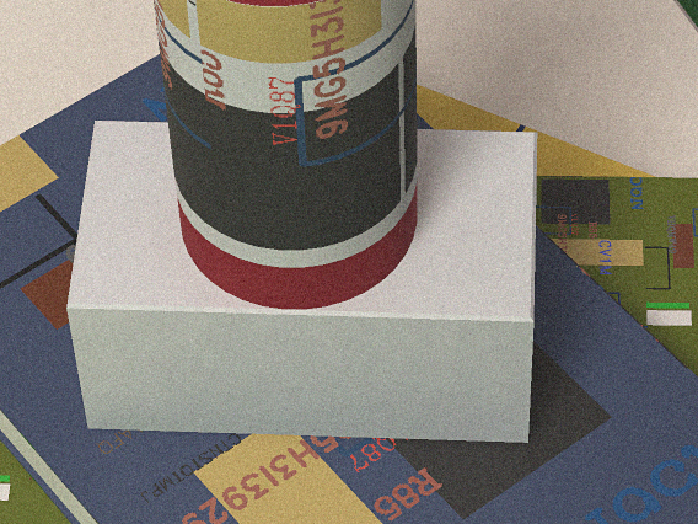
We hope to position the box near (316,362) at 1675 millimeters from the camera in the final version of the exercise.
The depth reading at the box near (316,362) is 606 millimeters.
